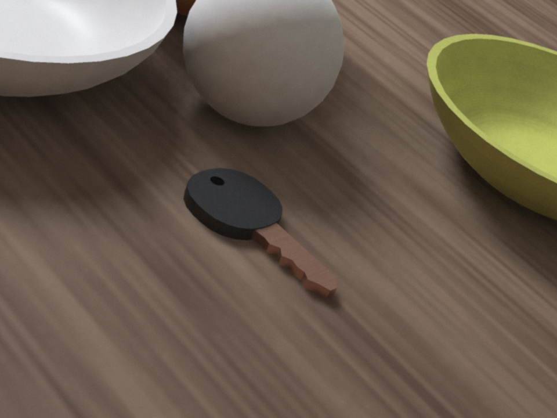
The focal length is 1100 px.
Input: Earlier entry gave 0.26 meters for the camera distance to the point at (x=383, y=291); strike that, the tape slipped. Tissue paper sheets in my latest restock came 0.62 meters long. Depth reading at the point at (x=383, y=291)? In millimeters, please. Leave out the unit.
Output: 278
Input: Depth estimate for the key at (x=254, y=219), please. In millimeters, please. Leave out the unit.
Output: 278
